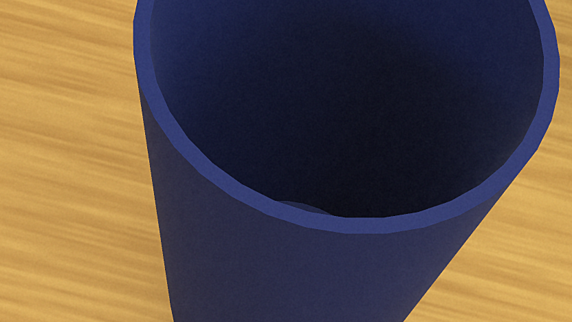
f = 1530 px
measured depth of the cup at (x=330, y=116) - 35 centimeters
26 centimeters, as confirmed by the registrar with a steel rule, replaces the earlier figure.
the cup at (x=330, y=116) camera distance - 26 centimeters
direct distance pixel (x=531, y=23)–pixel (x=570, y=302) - 9 centimeters
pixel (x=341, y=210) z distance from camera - 28 centimeters
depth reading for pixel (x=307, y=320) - 22 centimeters
